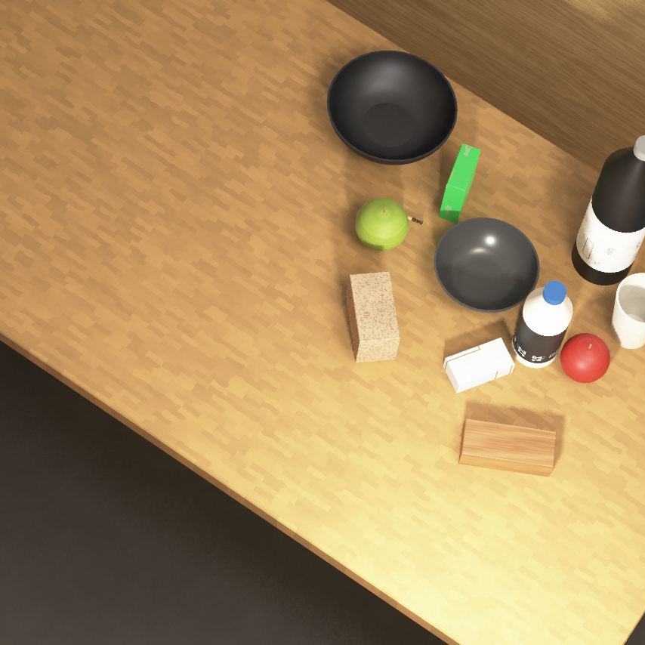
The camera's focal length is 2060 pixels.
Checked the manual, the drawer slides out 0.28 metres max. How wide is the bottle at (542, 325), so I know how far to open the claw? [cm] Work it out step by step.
Depth ≈ 274.5 cm
Endpoints: (520, 316), (565, 331)
Apparent size = √((565 - 520)² + (331 - 316)²) = 47 px
Actual size = depth · apparent size / focal length = 274.5 · 47 / 2060 = 6.3 cm
